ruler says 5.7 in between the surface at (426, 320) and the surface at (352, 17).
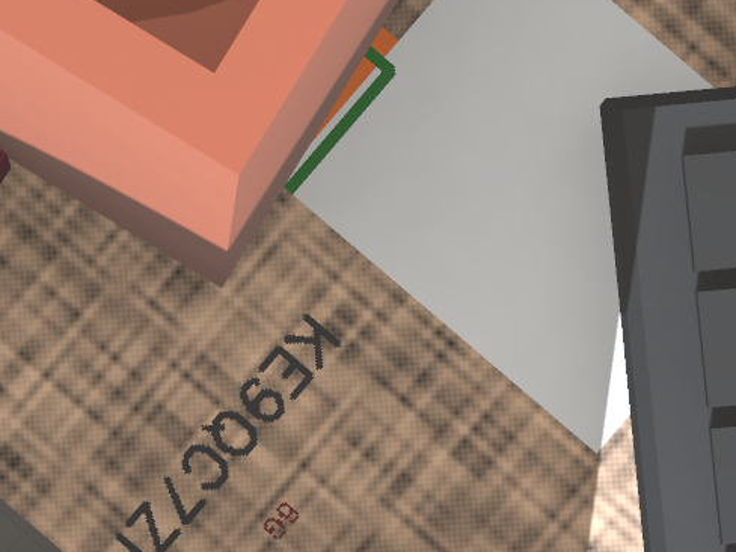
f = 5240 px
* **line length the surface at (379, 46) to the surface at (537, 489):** 2.9 in
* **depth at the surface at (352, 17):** 27.1 in
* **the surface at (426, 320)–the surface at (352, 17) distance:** 5.7 in
